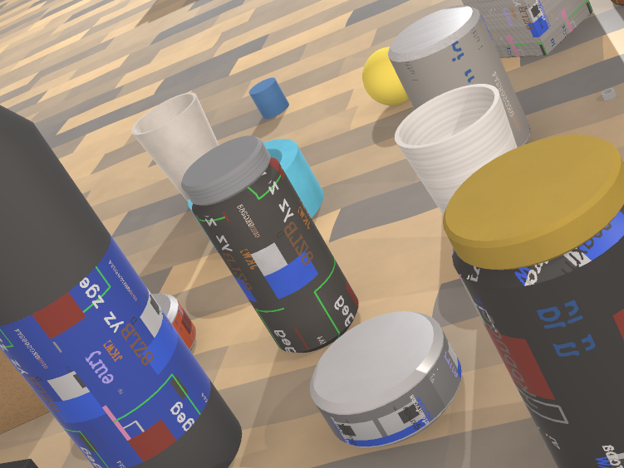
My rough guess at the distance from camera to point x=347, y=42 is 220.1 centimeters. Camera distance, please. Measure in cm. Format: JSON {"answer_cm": 122.8}
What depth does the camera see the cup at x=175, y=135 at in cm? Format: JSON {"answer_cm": 97.4}
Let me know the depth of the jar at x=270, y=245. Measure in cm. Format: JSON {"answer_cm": 67.4}
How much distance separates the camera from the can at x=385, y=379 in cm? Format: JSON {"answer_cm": 59}
